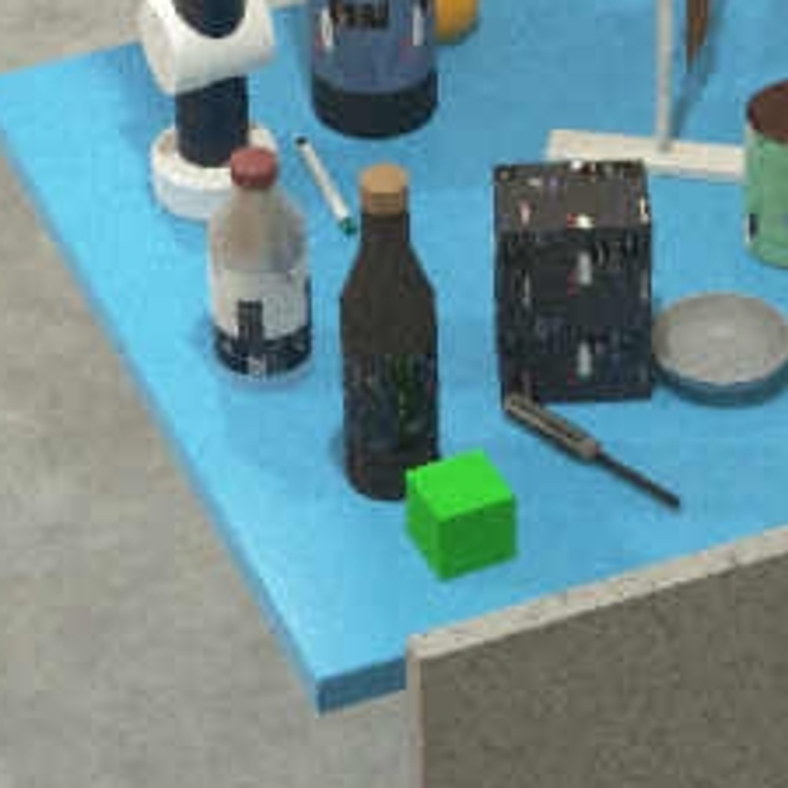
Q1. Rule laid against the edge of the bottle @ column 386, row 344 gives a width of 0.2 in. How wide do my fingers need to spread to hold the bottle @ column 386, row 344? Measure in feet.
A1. Roughly 0.2 feet. The 0.2 in figure must have the wrong number or unit.

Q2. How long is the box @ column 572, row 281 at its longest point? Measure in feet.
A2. approx. 0.5 feet

